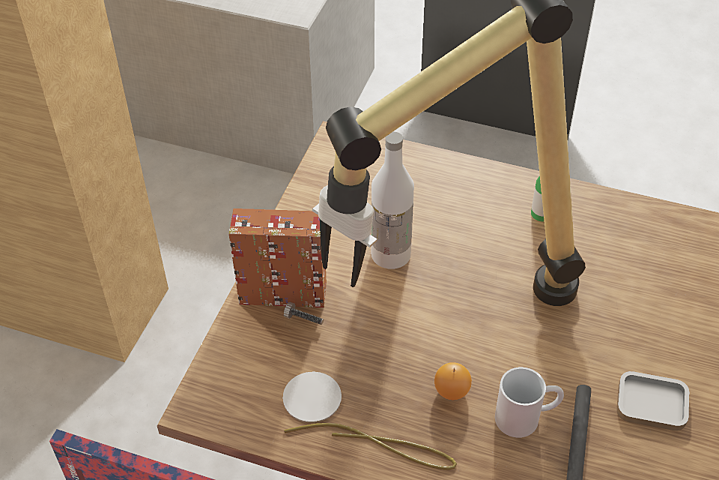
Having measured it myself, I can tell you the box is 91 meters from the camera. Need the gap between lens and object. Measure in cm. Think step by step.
91 meters can't be right, so I'll go by the picture.
Actual size ≈ 15.5 cm
Edge pixels: (232, 256), (321, 259)
Apparent size = √((321 − 232)² + (259 − 256)²) = 89 px
Focal length ≈ 1050 px
Distance = focal length × actual size / apparent size = 1050 × 15.5 / 89 = 182.9 cm
